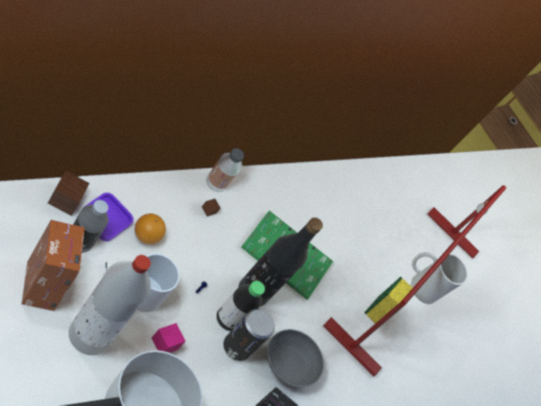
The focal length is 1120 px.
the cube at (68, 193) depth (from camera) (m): 2.3
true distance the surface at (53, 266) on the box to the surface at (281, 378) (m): 0.6
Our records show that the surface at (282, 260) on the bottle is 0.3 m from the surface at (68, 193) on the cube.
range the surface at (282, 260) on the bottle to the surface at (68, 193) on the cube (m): 0.3
